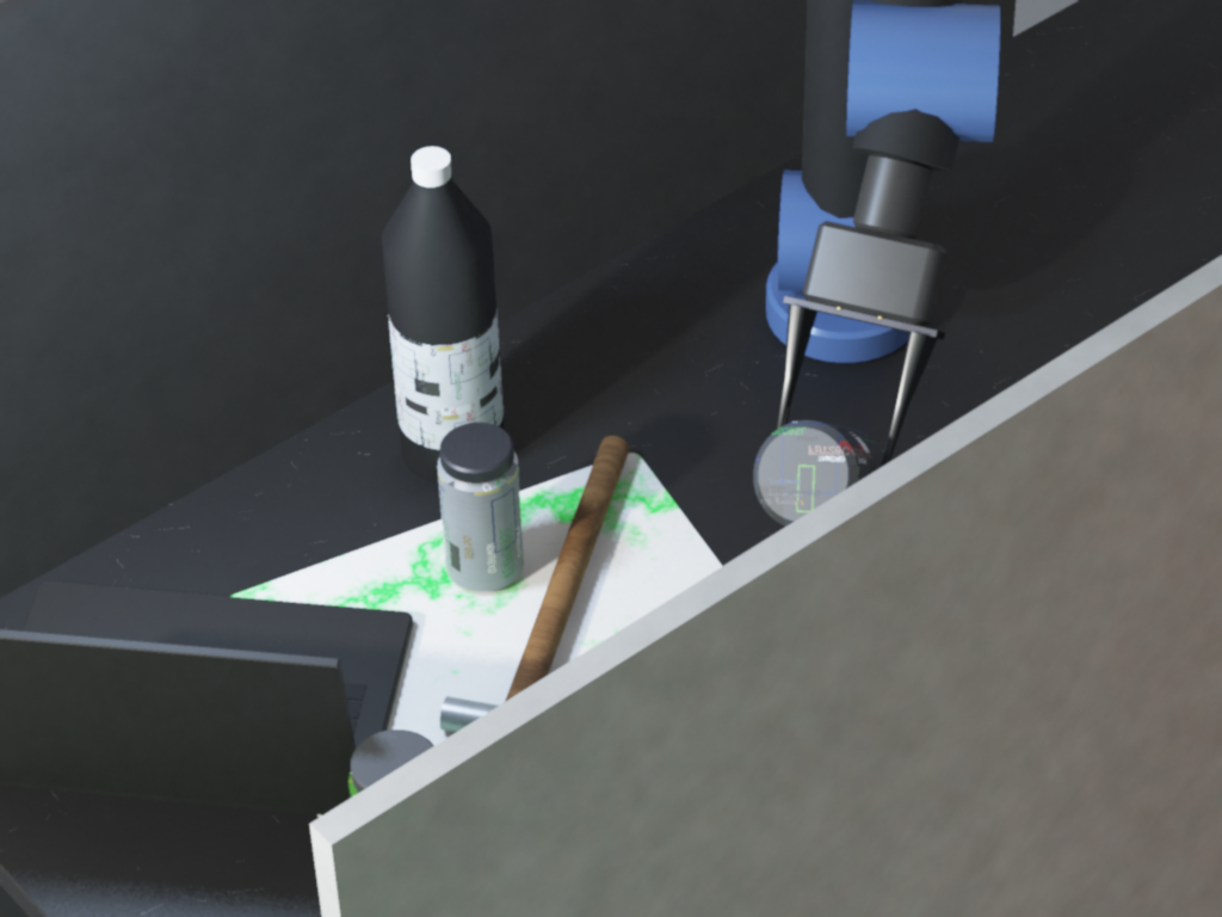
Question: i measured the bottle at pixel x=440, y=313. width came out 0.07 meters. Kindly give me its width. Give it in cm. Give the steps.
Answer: Physical size ≈ 7.0 cm, as given
There's nothing to calculate: the width is 7.0 cm.
